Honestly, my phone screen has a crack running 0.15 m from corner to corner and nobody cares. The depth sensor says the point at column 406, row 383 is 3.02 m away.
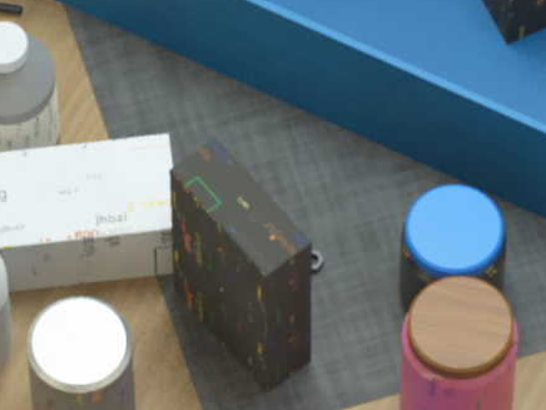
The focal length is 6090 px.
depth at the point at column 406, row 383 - 3.02 m
